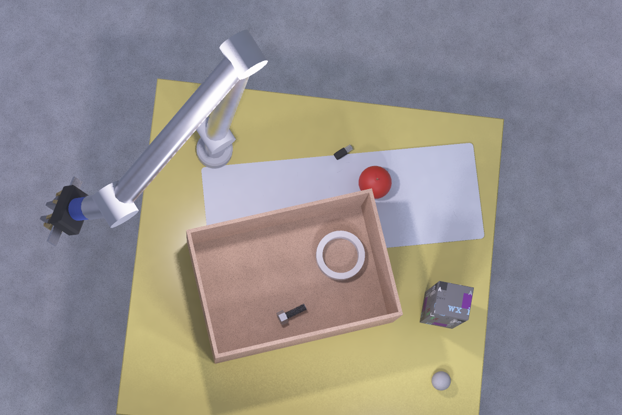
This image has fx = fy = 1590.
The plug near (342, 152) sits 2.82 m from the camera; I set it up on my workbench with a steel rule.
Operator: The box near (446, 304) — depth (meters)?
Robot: 2.63 m.
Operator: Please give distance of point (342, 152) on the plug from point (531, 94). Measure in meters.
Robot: 1 m.
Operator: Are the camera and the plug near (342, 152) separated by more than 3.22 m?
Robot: No.
